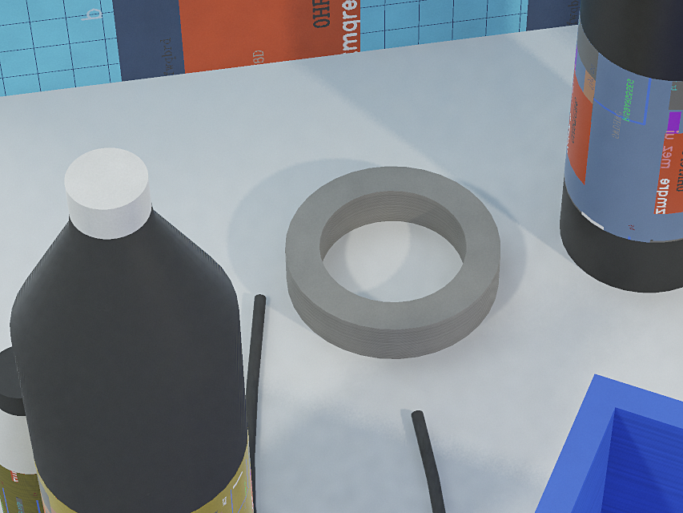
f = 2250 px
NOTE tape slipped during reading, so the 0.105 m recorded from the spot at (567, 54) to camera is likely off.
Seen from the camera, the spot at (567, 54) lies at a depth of 1.288 m.
